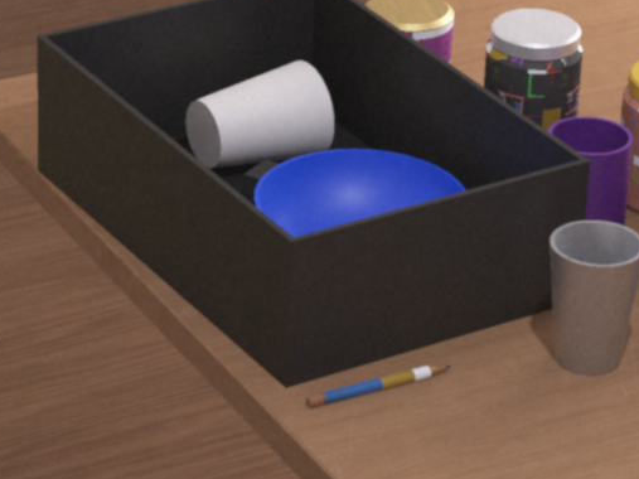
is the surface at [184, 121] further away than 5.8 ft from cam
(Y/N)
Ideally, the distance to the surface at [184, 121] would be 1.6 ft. Y.
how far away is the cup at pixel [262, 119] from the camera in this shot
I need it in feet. 8.4
